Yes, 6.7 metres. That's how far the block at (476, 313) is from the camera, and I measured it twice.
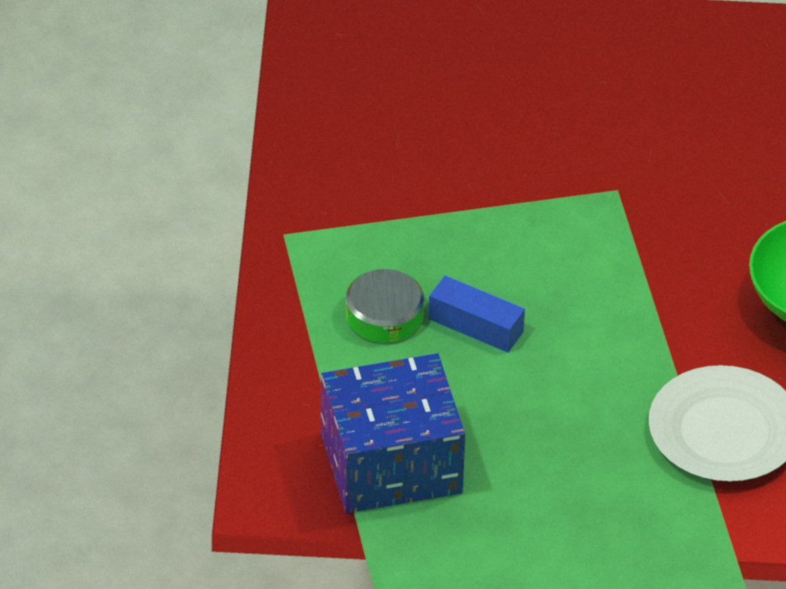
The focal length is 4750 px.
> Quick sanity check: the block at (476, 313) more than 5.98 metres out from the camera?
yes
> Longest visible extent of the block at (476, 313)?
0.14 metres end to end.
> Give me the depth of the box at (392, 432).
6.44 metres from the camera.
